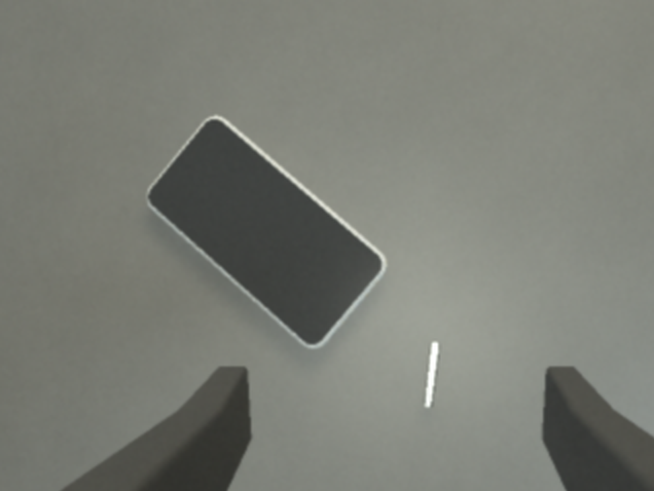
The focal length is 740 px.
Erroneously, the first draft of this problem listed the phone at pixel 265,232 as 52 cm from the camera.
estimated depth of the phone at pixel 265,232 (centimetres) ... 47.6
